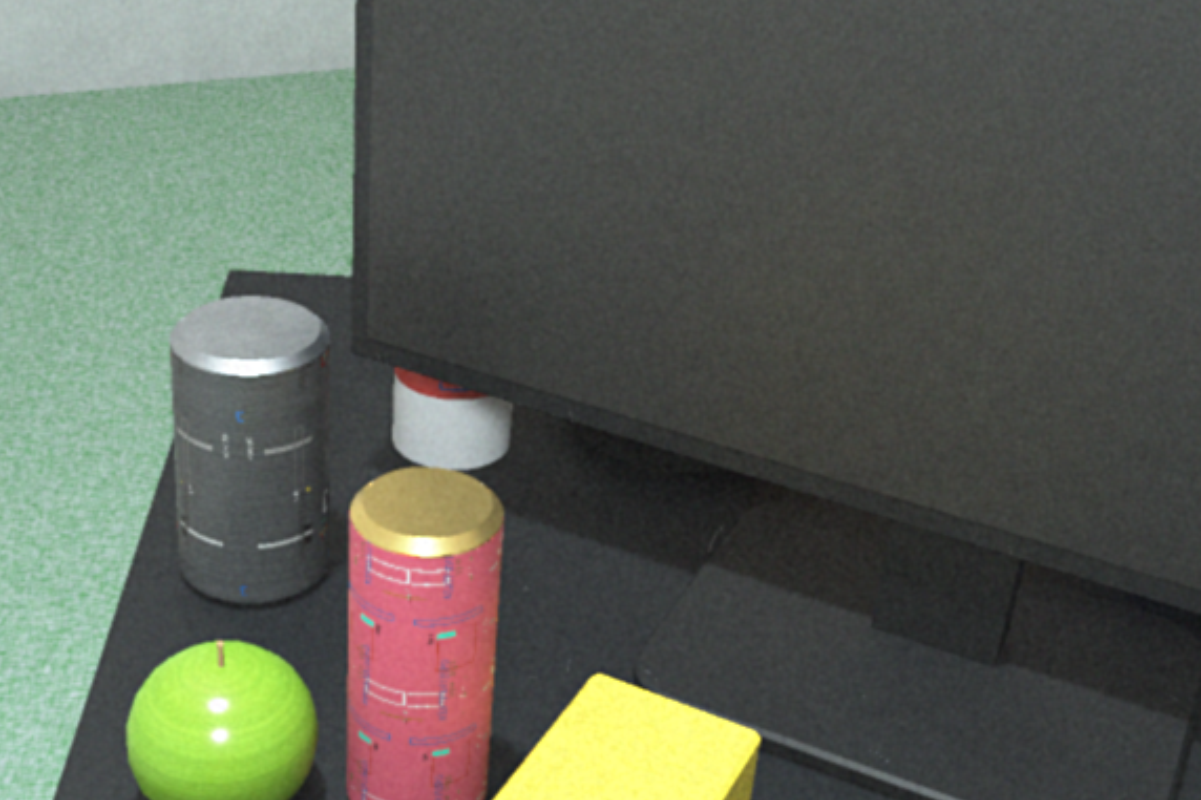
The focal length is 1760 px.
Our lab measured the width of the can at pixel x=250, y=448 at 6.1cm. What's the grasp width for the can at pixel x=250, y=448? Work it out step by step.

Actual span ≈ 6.1 cm (your figure)
Answer: 6.1 cm
